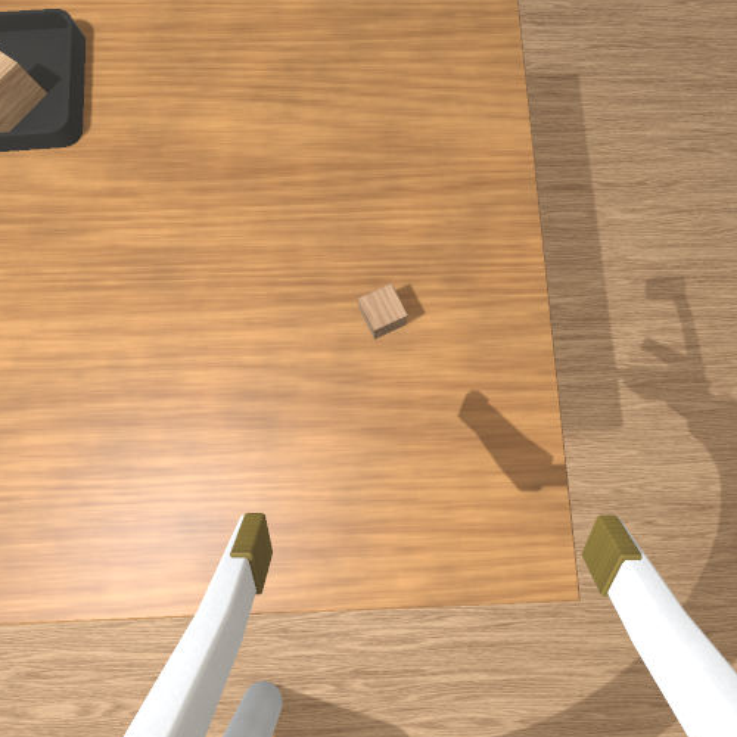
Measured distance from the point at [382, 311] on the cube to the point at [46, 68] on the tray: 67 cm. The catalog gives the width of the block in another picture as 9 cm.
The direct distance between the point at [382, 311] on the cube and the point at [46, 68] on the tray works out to 67 cm.
